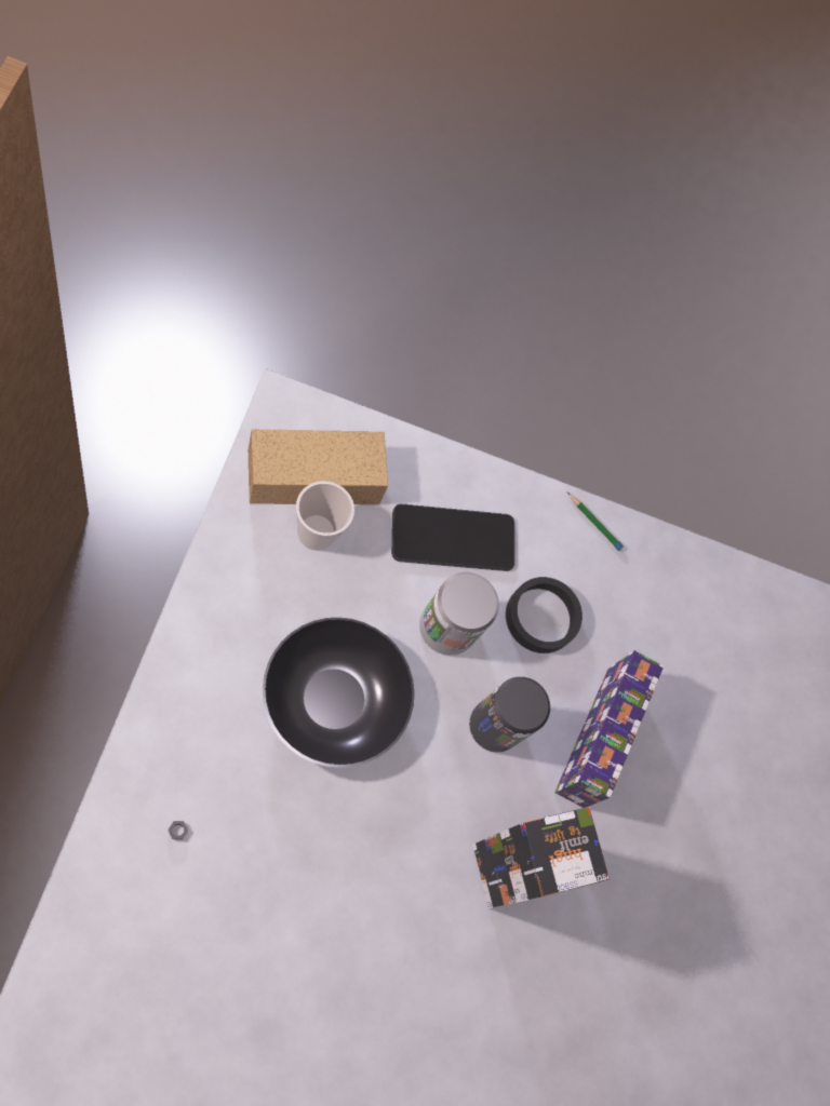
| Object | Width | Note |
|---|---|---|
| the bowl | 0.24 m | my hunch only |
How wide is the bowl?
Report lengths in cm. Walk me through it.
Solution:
Depth ≈ 137.4 cm
Edge pixels: (284, 638), (391, 746)
Size in the image = sqrt((391 - 284)^2 + (746 - 638)^2) = 152 px
Focal length ≈ 1180 px
Actual size = depth * size in the image / focal length = 137.4 * 152 / 1180 = 17.7 cm
